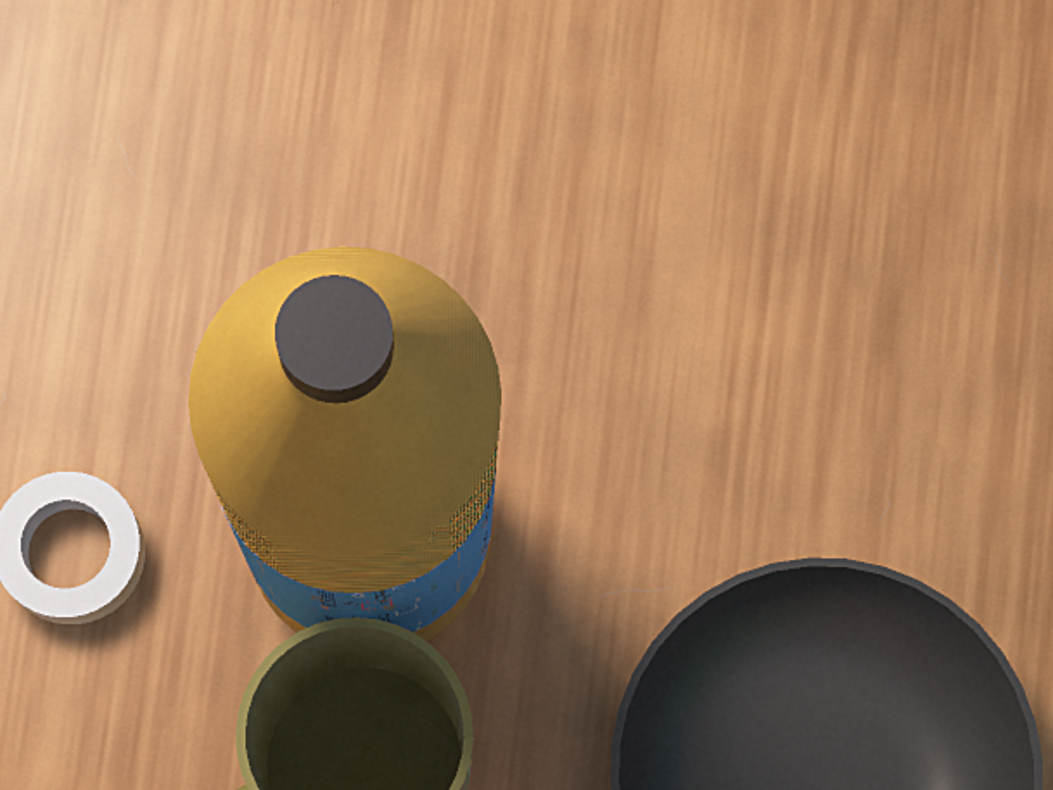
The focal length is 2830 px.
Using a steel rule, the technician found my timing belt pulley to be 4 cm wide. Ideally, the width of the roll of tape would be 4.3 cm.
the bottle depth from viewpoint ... 74.7 cm
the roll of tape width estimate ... 5.5 cm
